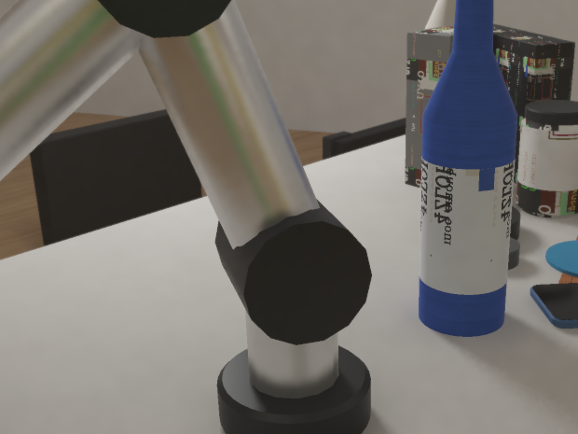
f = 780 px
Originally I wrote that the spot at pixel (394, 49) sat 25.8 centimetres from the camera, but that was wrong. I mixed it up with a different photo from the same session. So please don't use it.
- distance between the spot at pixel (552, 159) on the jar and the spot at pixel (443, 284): 31.9 centimetres
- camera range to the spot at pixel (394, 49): 366.5 centimetres
